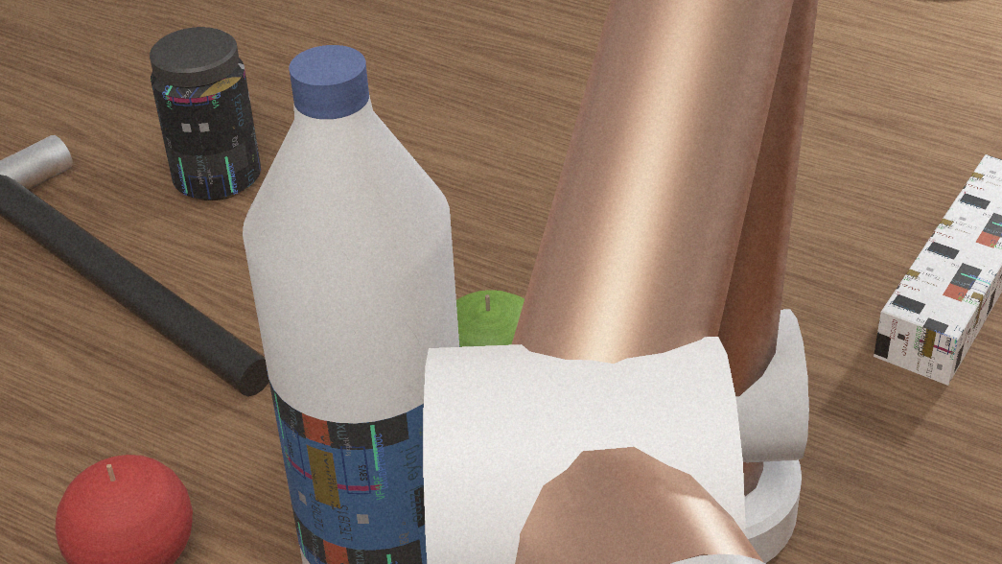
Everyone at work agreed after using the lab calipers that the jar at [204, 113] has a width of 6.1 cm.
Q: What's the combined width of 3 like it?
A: That would be 18.3 cm.
